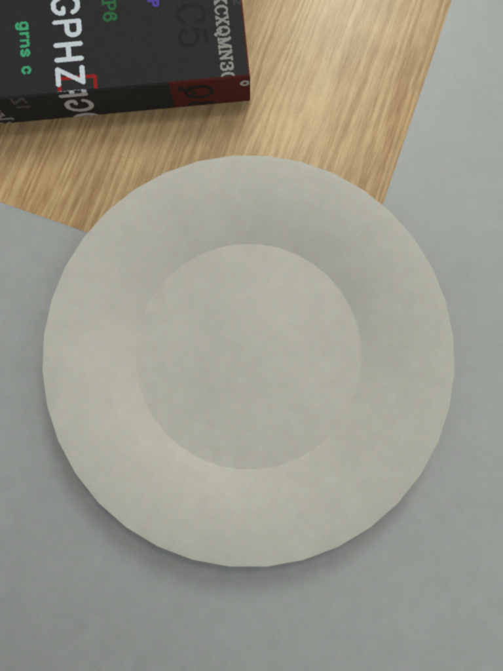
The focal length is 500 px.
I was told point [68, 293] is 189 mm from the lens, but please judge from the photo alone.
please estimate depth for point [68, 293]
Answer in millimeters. approx. 256 mm
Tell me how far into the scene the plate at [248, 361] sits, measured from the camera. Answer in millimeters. approx. 263 mm
